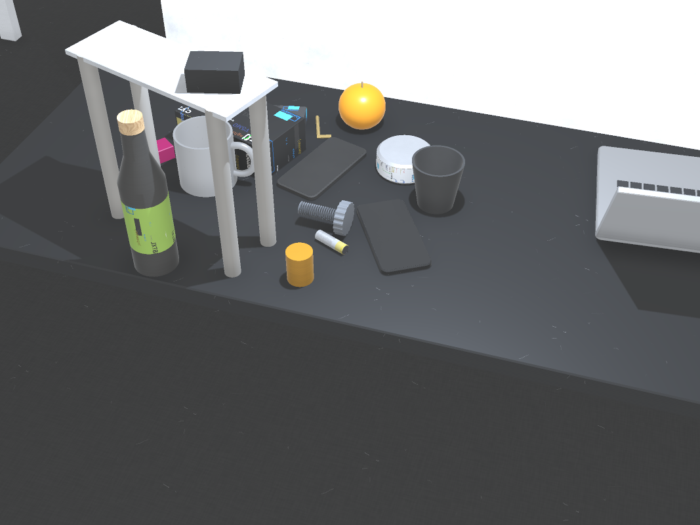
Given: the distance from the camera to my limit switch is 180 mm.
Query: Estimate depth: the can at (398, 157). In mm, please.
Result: The can at (398, 157) sits about 1385 mm away.
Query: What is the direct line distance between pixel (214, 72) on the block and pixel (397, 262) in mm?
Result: About 354 mm, straight-line.
